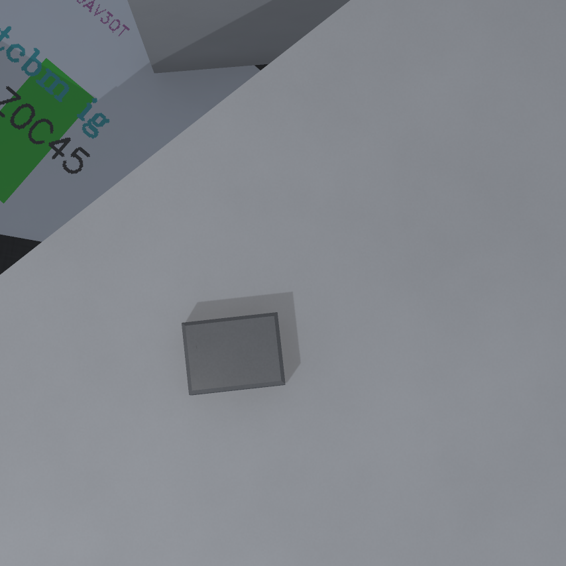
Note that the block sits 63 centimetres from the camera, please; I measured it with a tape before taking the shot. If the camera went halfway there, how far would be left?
31.5 centimetres.
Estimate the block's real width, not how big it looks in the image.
Approximately 4.3 centimetres.
